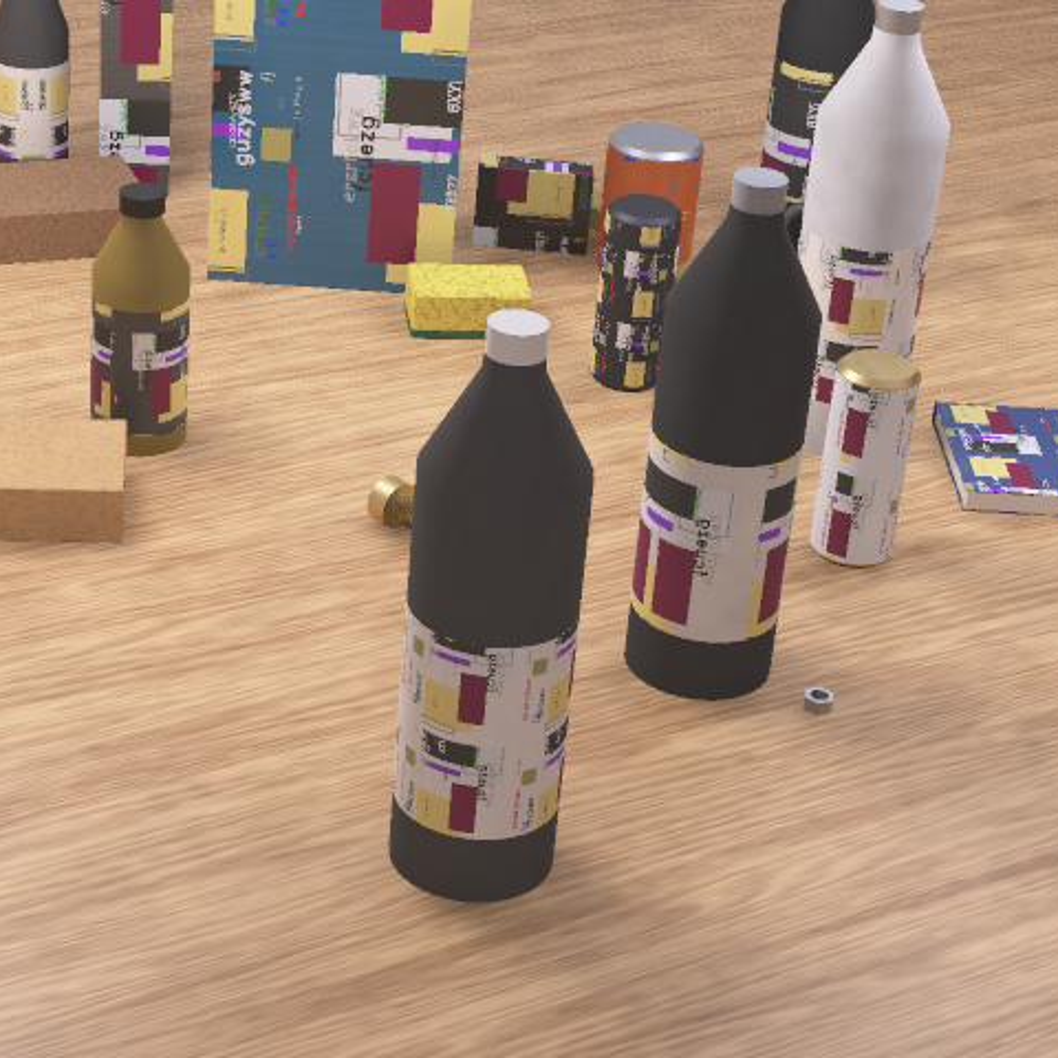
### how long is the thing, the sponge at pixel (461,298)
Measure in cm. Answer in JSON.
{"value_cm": 9}

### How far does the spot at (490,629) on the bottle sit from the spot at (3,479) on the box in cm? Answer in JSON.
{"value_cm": 48}

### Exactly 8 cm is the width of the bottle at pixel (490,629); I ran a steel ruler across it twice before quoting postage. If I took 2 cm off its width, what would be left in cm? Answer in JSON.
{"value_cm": 6}

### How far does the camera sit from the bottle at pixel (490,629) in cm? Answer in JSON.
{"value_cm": 127}

